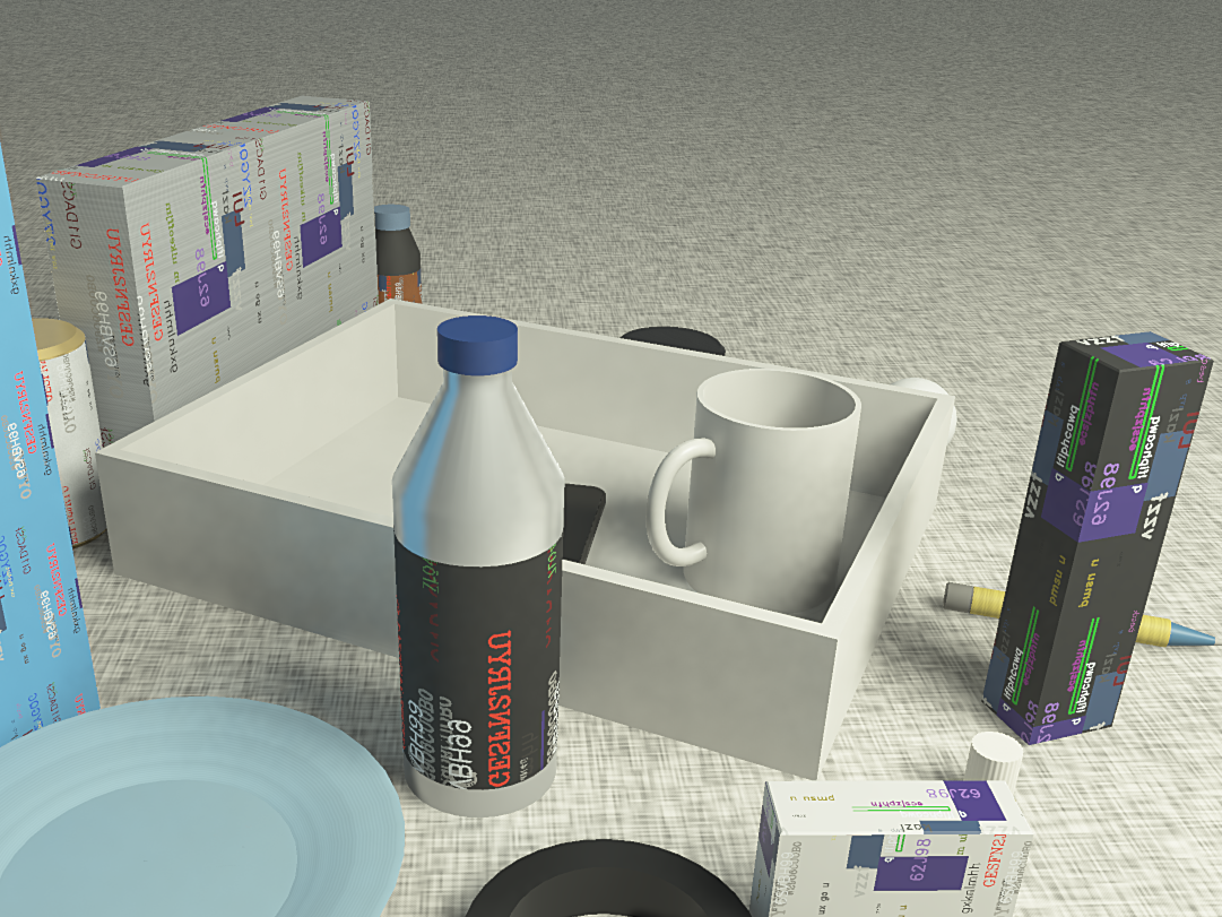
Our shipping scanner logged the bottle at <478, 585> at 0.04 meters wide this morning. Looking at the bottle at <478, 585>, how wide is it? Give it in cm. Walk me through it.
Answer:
Physical span = 4.0 cm (your figure)
Answer: 4.0 cm
